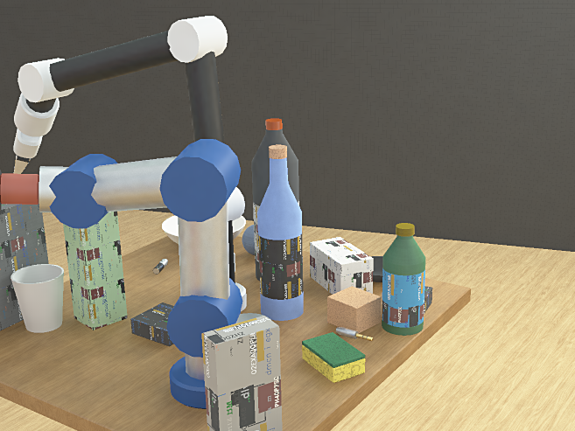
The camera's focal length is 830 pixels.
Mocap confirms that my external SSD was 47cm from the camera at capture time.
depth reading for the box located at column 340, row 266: 149cm.
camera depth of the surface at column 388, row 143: 402.8cm.
